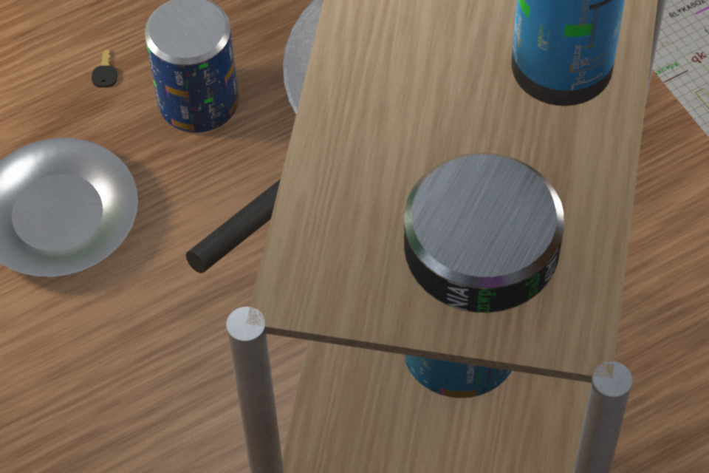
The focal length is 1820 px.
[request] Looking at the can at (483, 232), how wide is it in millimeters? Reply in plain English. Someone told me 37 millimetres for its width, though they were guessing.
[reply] For the can at (483, 232), the width is 83 millimetres.
